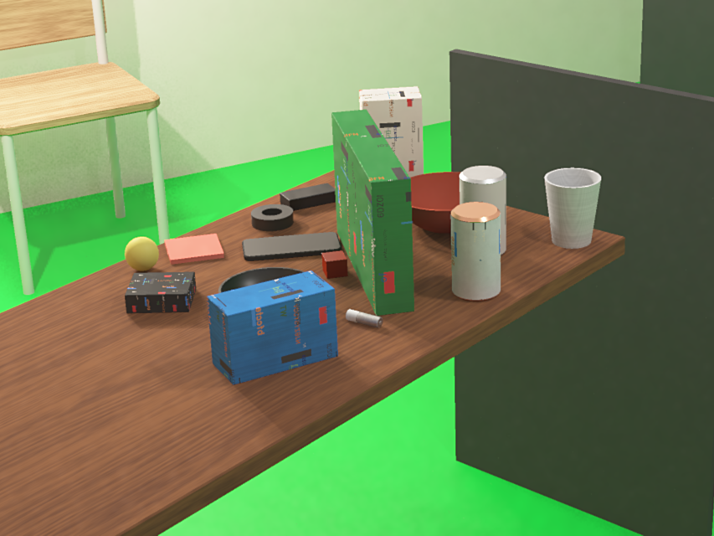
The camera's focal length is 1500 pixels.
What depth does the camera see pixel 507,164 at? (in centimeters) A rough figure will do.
271 centimeters
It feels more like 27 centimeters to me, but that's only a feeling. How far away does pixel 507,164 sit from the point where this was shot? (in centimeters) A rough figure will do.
271 centimeters
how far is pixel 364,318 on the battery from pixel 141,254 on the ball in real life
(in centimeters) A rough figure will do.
37 centimeters
